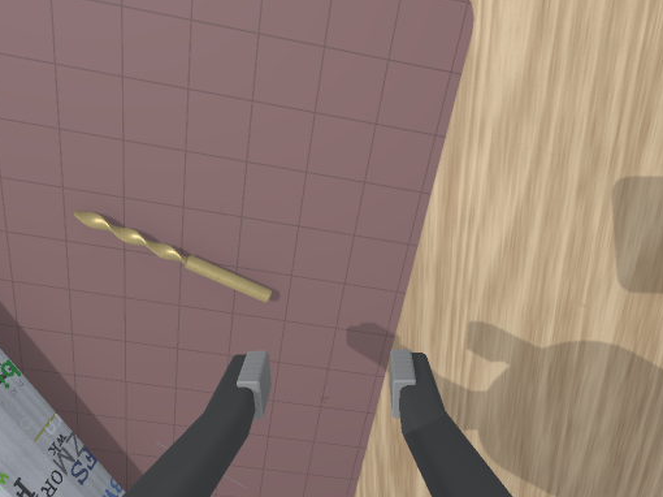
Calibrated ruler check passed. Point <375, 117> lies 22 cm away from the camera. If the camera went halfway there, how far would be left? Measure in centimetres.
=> 11 cm.
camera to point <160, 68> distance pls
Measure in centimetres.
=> 21.6 cm.
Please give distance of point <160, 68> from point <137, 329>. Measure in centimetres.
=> 14.2 cm.
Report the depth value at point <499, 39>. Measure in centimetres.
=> 20.4 cm.
